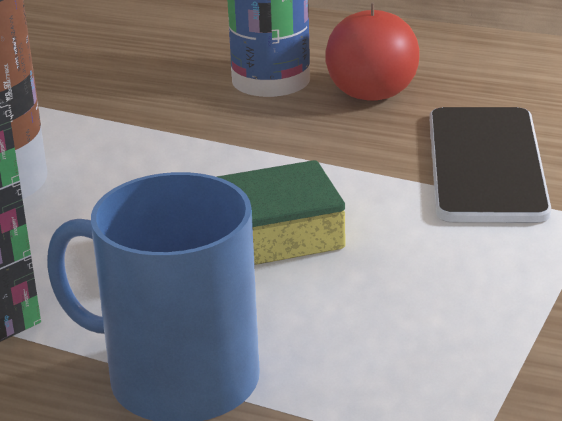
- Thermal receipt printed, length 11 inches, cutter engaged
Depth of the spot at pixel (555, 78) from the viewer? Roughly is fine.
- 43 inches
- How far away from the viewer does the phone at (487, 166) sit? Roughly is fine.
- 38 inches
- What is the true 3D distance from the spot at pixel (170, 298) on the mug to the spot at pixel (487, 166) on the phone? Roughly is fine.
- 13 inches
